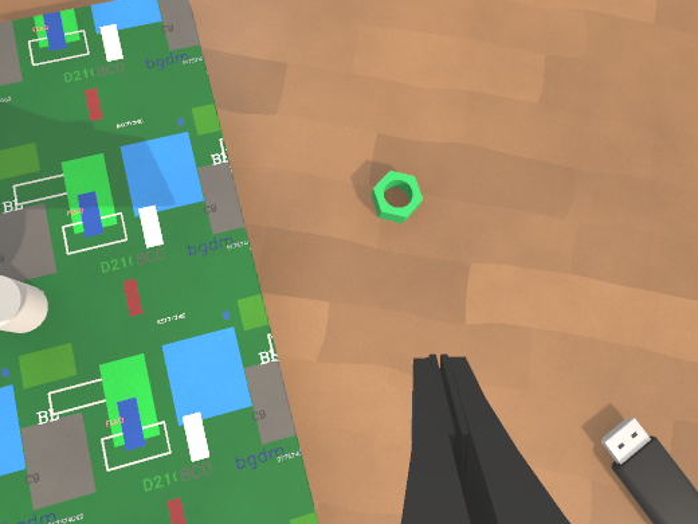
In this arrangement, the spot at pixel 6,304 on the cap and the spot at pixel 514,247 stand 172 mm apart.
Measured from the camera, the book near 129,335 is 185 mm away.
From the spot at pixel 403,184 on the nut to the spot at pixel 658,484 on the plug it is 134 mm.
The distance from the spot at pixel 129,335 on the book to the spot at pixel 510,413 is 134 mm.
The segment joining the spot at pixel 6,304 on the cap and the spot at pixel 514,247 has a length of 172 mm.
